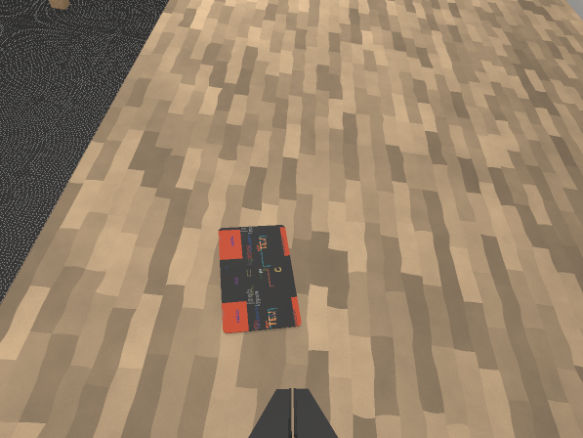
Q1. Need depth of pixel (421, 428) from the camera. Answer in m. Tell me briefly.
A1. The distance from the camera to pixel (421, 428) is 0.24 metres.

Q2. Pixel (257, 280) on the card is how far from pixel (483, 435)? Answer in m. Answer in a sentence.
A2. The straight-line distance between pixel (257, 280) on the card and pixel (483, 435) is 0.175 metres.

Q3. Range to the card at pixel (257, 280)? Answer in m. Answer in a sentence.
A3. The camera is separated from the card at pixel (257, 280) by 0.285 metres.

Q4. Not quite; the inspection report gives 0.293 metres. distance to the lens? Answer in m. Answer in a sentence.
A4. Seen from the camera, the card at pixel (257, 280) lies at a depth of 0.293 metres.

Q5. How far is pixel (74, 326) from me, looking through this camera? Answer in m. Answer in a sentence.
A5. Relative to the camera, pixel (74, 326) sits at a depth of 0.257 metres.

